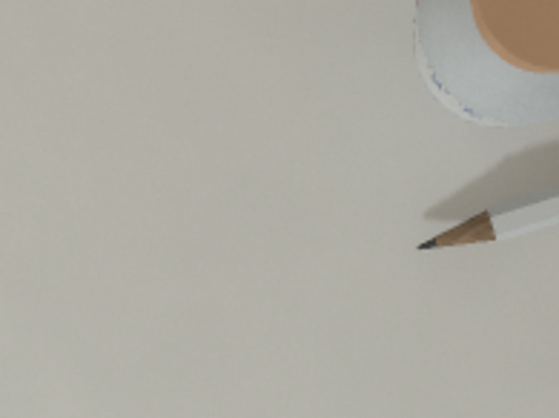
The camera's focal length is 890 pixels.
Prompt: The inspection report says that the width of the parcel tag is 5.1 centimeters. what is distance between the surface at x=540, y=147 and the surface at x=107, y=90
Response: As the crow flies, the surface at x=540, y=147 to the surface at x=107, y=90 is 12.9 centimeters.

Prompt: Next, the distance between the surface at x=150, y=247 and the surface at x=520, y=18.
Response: A string stretched from the surface at x=150, y=247 to the surface at x=520, y=18 would measure 15.1 centimeters.

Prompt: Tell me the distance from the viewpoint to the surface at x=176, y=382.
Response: The range from the camera to the surface at x=176, y=382 is 28.1 centimeters.

